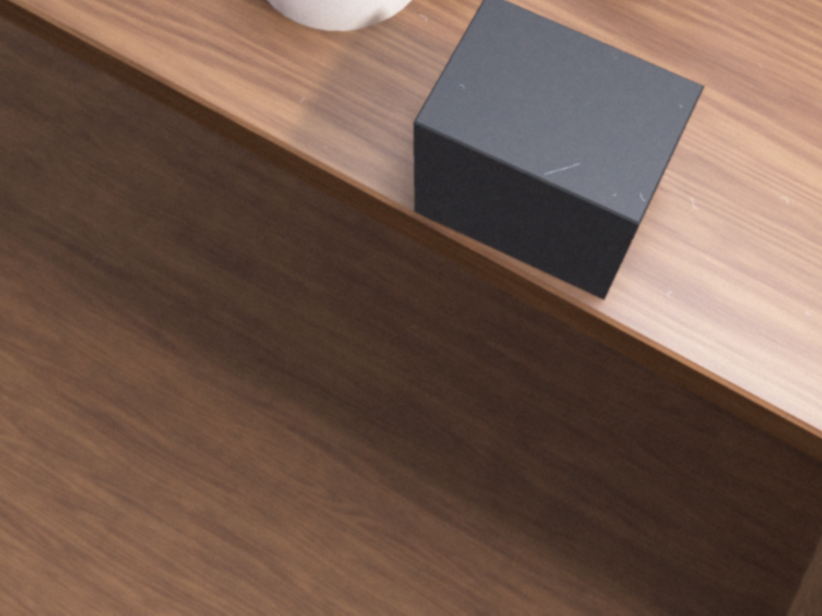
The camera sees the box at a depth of 40.4 centimetres.
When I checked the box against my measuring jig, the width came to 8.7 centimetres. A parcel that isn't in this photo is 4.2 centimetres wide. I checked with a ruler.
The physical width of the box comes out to 8.7 centimetres.
